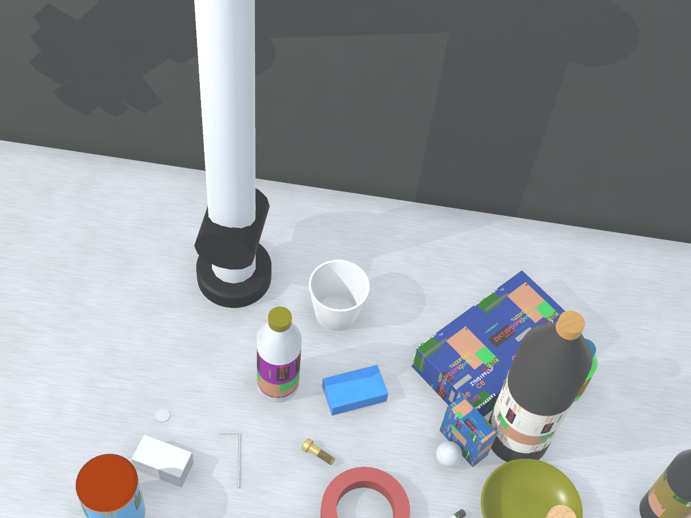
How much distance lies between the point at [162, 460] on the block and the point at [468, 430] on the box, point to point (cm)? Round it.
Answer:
40 cm.
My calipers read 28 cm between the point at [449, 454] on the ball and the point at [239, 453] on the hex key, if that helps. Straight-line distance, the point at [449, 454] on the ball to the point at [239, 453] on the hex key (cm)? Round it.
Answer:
28 cm.
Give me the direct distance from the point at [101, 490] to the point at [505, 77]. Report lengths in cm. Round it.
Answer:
74 cm.
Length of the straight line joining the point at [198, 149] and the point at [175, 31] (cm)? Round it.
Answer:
25 cm.
